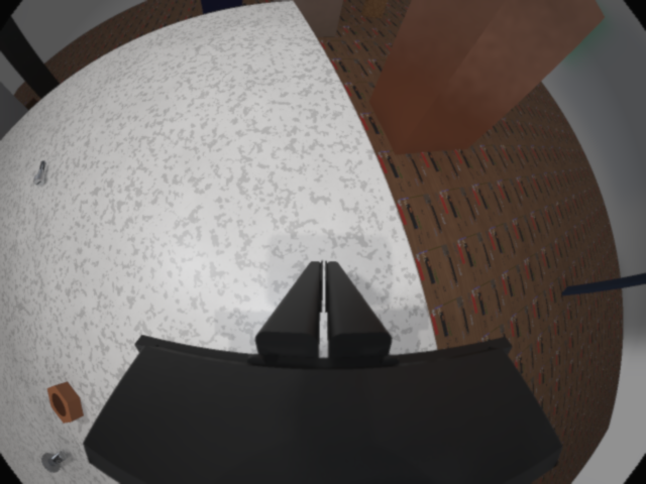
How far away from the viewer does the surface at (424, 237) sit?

Depth: 1.11 m.

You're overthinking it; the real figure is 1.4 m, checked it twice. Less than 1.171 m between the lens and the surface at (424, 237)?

No.

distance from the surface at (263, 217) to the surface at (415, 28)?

1.376 m

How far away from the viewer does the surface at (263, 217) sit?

That's 0.181 m.

